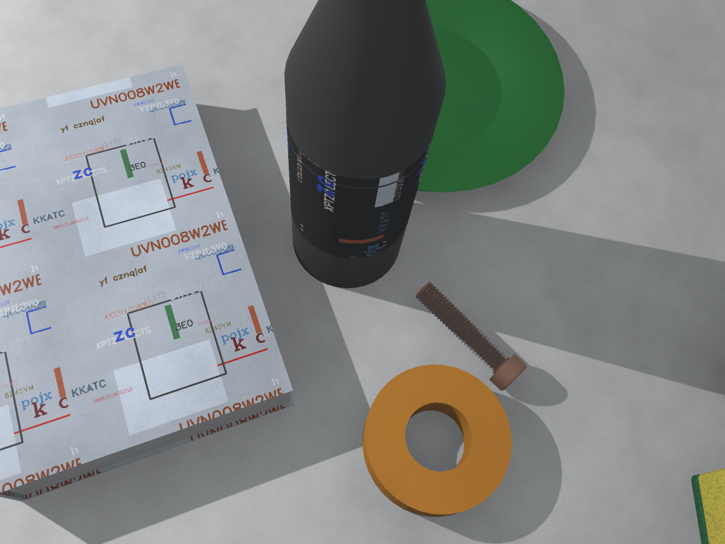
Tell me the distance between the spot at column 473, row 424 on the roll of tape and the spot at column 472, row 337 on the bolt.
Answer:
4.6 cm
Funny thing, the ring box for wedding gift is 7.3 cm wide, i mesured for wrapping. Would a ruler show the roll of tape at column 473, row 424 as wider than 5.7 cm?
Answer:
yep
